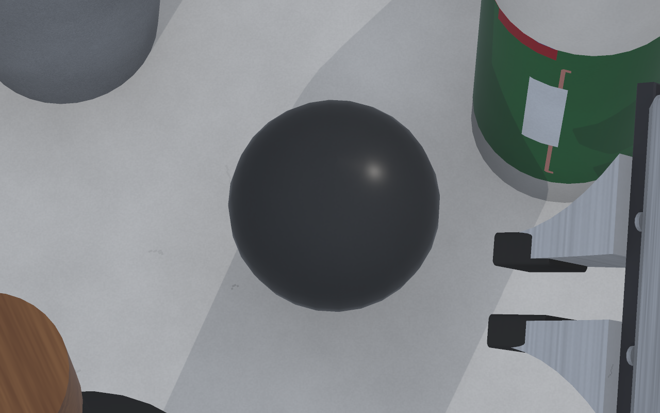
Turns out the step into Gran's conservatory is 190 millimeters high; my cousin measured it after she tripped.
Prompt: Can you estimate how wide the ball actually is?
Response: 65 millimeters

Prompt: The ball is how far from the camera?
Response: 609 millimeters

